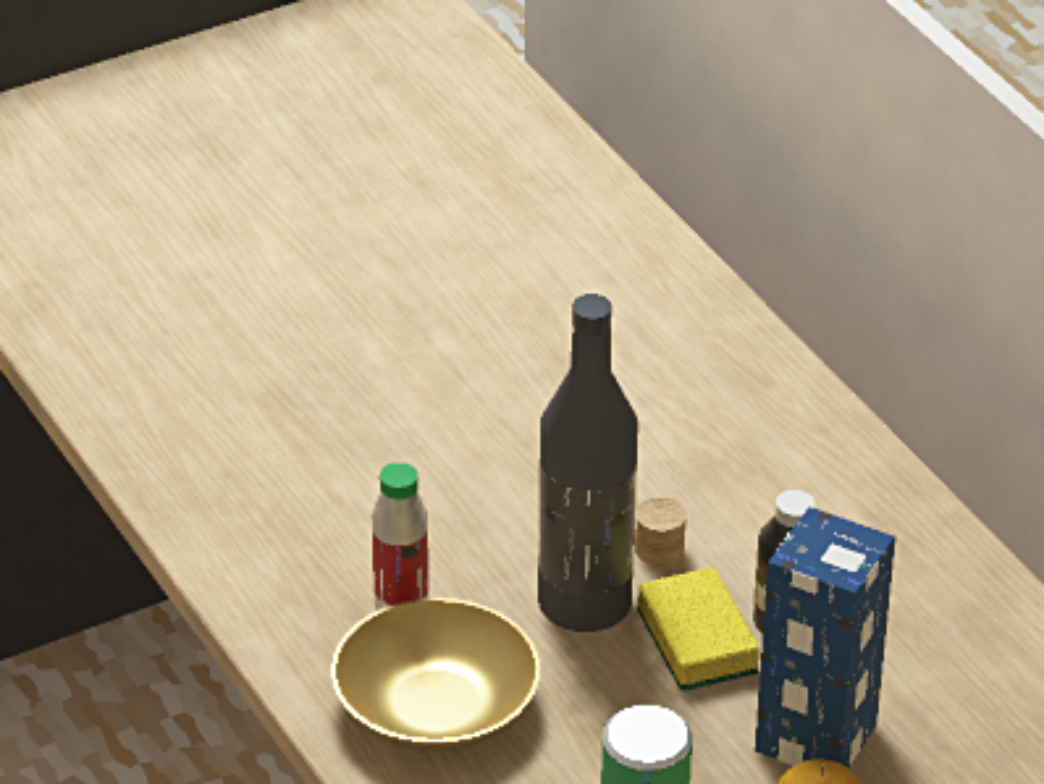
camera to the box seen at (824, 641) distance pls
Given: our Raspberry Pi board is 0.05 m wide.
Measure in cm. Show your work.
Real size ≈ 9.5 cm
Endpoints: (763, 632), (883, 644)
Apparent size = √((883 − 763)² + (644 − 632)²) = 121 px
Focal length ≈ 3730 px
Depth = focal length × real size ÷ apparent size = 3730 × 9.5 ÷ 121 = 292.9 cm
